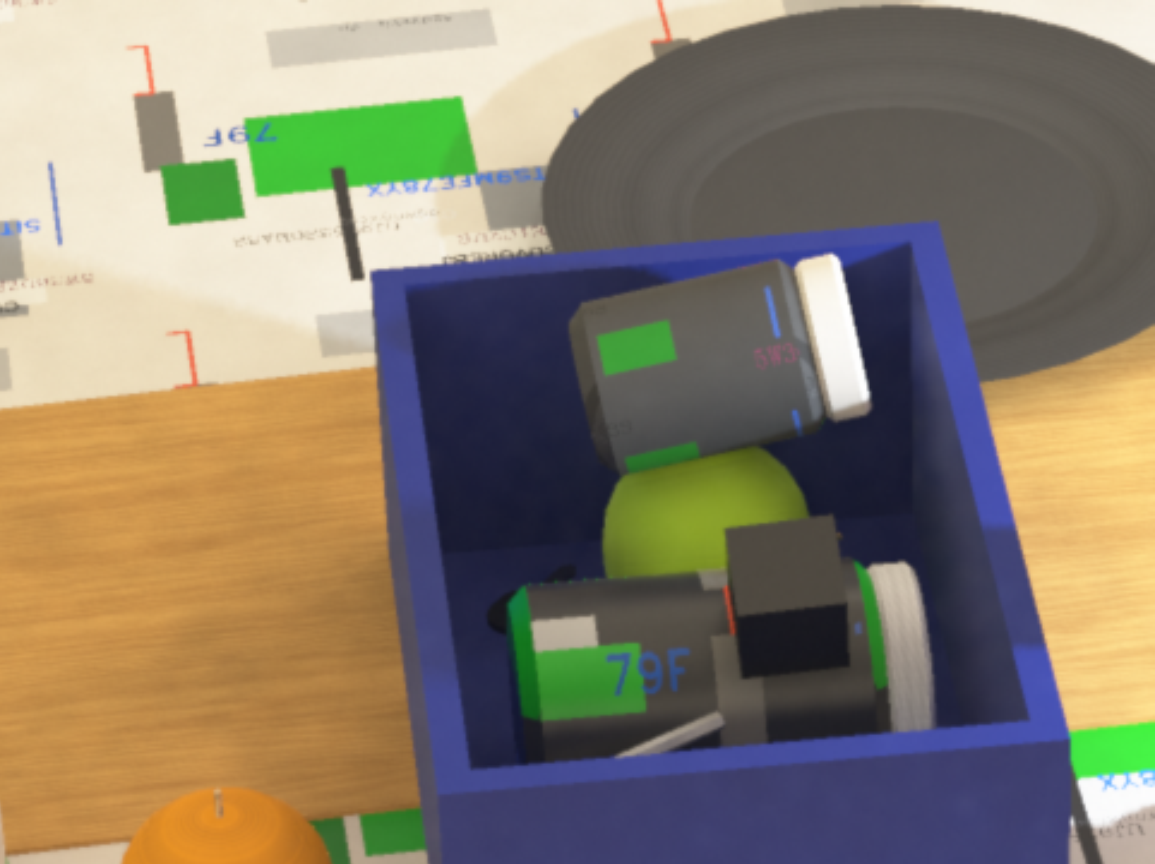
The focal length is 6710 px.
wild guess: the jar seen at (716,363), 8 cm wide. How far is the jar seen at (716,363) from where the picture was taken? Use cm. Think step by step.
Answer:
True size ~ 6.1 cm
Opposite edges: (698, 276), (737, 450)
Apparent size = sqrt((737 - 698)**2 + (450 - 276)**2) = 178 px
Distance = focal length * true size / apparent size = 6710 * 6.1 / 178 = 229.9 cm
